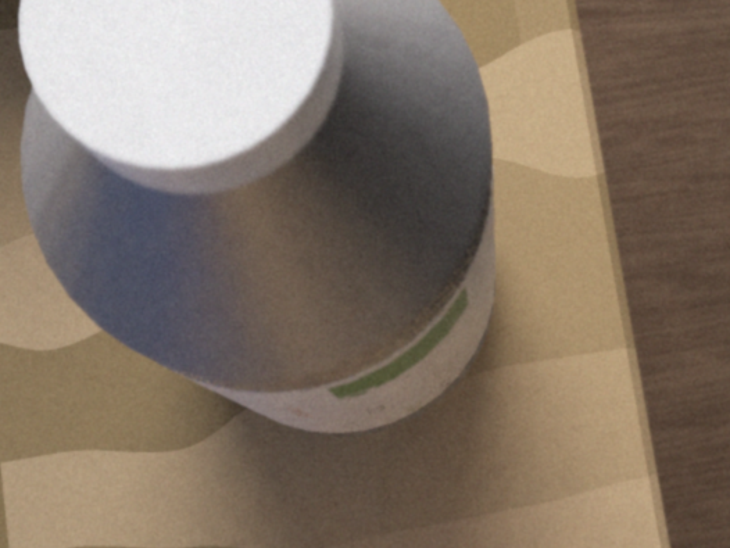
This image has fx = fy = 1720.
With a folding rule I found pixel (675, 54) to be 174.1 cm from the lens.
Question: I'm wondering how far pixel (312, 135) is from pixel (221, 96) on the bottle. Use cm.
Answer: 3 cm

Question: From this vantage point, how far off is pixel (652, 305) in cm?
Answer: 170.5 cm

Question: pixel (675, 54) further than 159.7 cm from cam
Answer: yes

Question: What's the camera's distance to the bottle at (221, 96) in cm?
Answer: 22.9 cm

